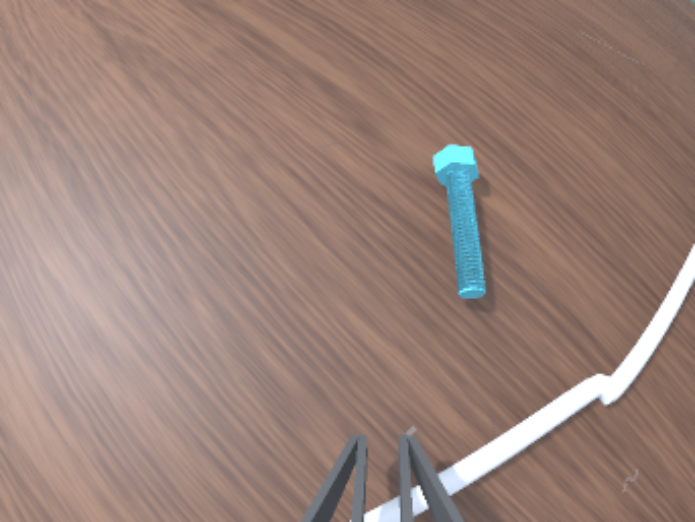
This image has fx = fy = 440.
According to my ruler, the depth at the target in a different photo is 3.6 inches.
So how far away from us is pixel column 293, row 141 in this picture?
5.6 inches.
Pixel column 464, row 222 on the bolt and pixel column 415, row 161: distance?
1.2 inches.
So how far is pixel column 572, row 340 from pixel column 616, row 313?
0.9 inches.
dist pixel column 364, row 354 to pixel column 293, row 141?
2.9 inches.
